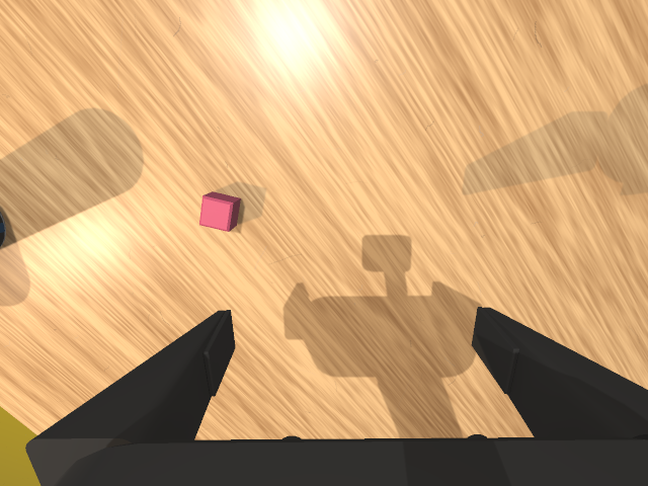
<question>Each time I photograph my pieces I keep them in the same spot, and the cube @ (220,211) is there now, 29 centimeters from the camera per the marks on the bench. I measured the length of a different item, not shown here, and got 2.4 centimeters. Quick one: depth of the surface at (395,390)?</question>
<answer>37.6 centimeters</answer>
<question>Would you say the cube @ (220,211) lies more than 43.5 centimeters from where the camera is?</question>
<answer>no</answer>
